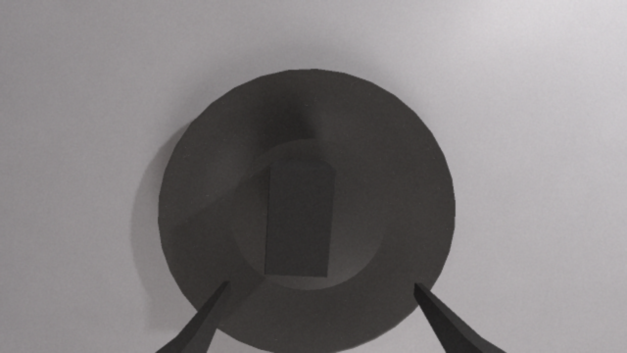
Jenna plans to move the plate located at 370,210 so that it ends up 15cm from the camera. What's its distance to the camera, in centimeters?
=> 23.8 cm
